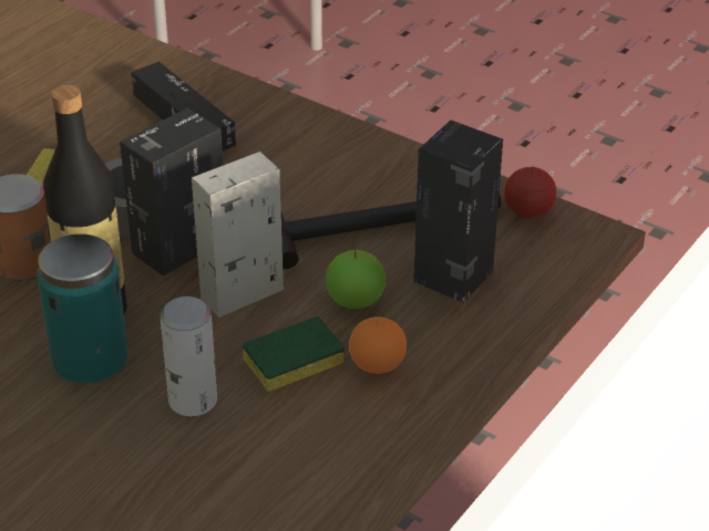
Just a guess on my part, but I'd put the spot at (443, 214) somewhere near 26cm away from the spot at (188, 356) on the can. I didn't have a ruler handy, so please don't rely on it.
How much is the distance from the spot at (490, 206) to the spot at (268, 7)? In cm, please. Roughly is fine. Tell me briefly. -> That's roughly 236cm.
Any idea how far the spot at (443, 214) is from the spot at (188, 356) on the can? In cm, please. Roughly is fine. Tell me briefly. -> Around 35cm, point to point.
